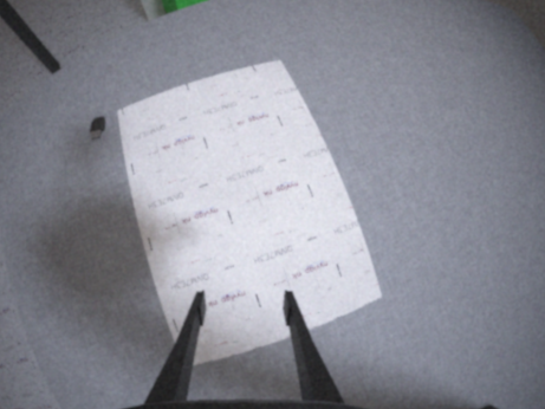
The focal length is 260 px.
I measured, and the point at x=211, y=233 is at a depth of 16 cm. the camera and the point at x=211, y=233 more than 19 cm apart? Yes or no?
No.
